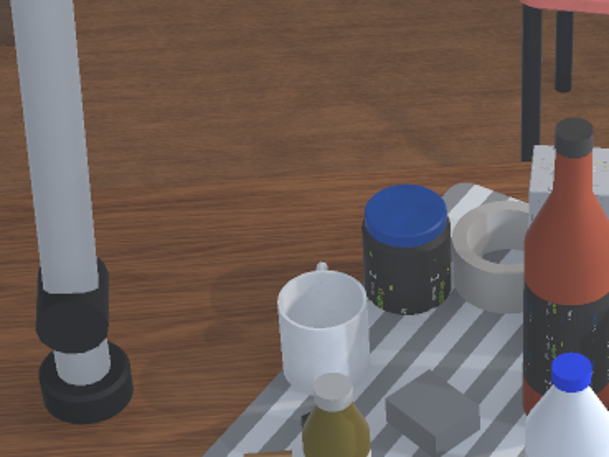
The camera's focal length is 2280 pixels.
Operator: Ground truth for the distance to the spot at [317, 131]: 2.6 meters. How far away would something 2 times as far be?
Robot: Going by the figure you gave, it's 5.2 meters.
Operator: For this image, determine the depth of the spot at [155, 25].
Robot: 2.77 meters from the camera.
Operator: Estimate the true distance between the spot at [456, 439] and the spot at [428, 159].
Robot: 1.18 meters
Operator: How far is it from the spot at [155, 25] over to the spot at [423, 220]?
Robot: It comes to 1.37 meters.
